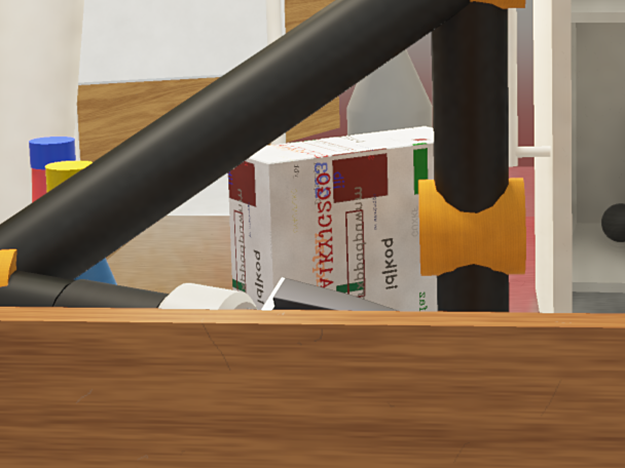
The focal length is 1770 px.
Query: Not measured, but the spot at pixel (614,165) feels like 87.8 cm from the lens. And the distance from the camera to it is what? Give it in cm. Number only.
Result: 187.8
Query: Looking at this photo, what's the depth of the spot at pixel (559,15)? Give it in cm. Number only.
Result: 126.9
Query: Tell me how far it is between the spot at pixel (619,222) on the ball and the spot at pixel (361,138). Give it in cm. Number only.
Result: 58.3
